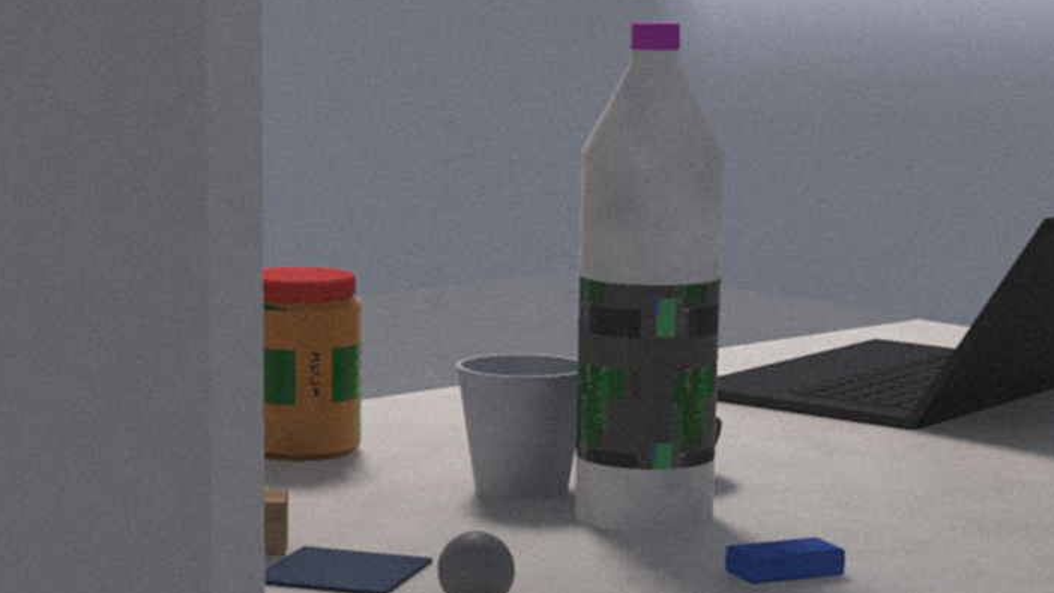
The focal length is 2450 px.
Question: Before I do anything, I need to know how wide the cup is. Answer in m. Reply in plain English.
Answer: roughly 0.07 m

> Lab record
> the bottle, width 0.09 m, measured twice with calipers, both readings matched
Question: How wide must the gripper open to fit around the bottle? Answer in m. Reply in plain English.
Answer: 0.09 m, as you mentioned.

